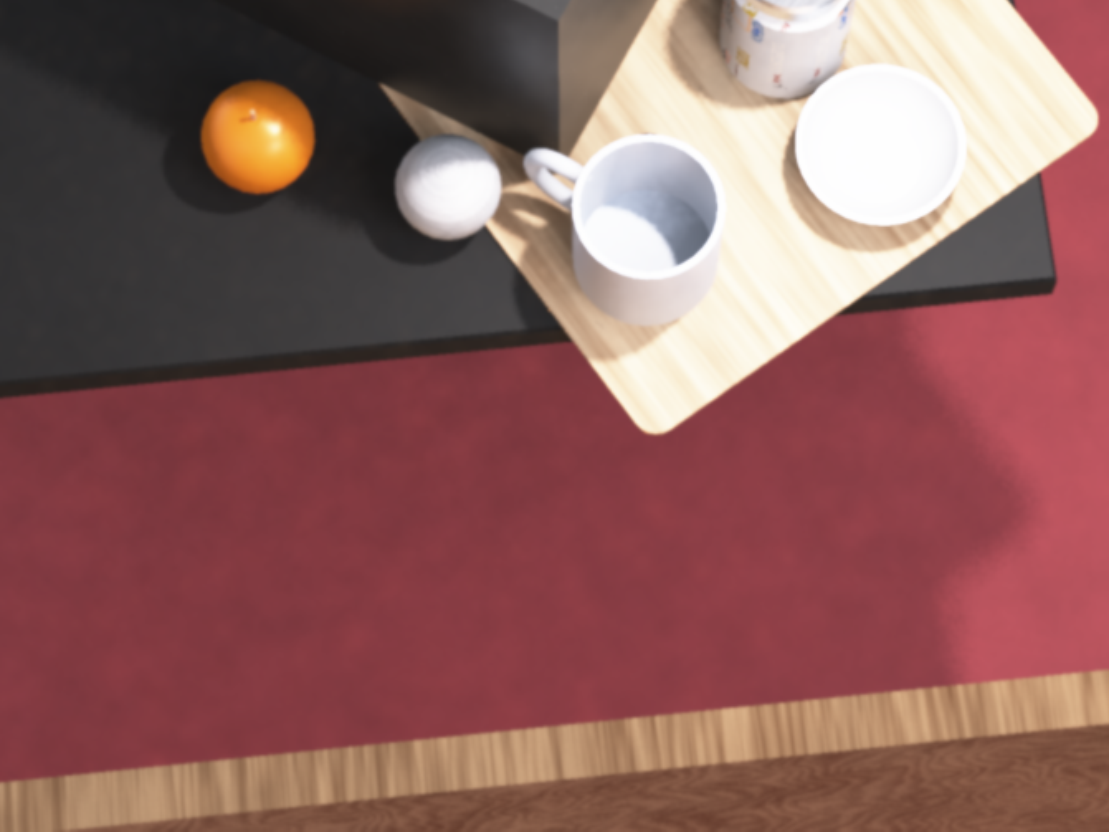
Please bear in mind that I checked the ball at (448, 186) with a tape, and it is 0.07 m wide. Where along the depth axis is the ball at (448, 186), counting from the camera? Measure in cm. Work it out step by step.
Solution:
Physical size = 7.0 cm (from the question)
Endpoints: (395, 186), (499, 186)
Apparent size = 499 - 395 = 104 px
Focal length ~ 3800 px
Distance from the camera = focal length * physical size / apparent size = 3800 * 7.0 / 104 = 255.8 cm
